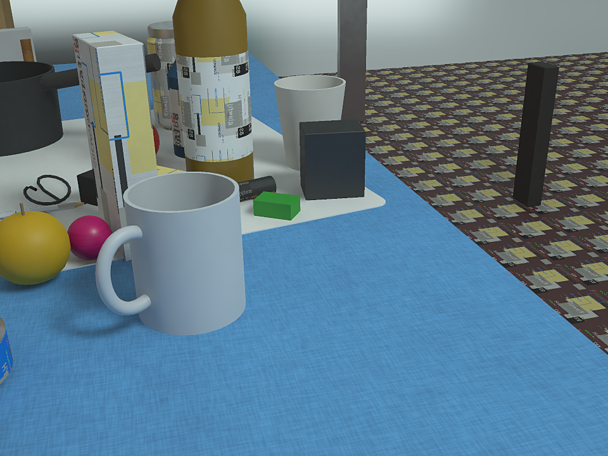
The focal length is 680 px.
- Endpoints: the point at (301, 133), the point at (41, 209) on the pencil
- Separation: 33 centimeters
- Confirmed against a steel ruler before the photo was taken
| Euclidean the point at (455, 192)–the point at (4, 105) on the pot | 278.9 centimeters |
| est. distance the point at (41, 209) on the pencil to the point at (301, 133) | 33 centimeters |
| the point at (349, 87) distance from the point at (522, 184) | 171.2 centimeters |
